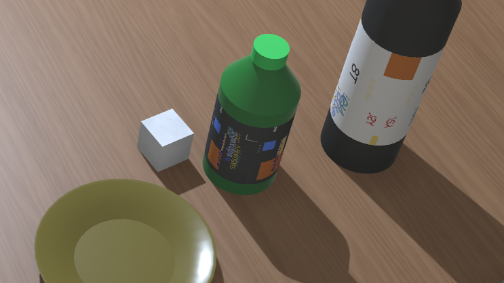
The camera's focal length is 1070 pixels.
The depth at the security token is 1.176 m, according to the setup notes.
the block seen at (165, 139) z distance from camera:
0.953 m
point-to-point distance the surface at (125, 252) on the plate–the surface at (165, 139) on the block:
0.113 m
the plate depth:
0.907 m
